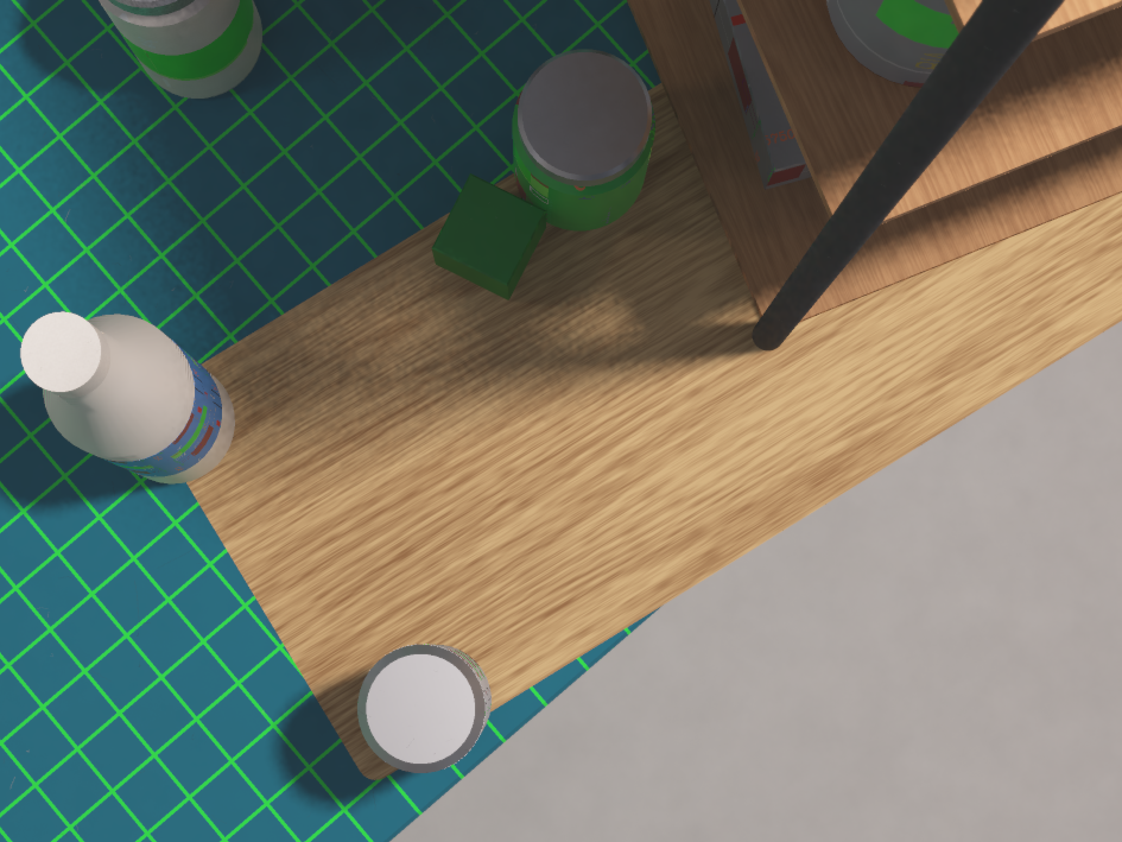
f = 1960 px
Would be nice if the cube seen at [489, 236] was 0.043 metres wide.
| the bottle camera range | 0.783 metres |
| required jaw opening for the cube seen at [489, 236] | 0.042 metres |
